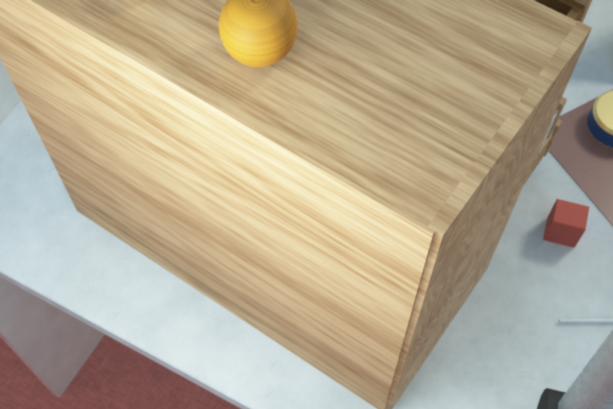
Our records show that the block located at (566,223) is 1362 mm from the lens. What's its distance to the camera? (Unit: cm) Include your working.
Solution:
Distance = 136.2 cm (as stated)
Answer: 136.2 cm
